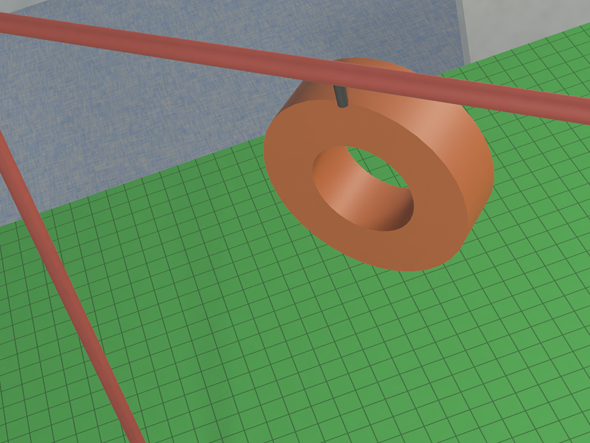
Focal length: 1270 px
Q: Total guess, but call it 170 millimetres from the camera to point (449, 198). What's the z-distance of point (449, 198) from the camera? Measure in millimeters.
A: ~346 millimetres.
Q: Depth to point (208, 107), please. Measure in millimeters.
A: ~2499 millimetres.
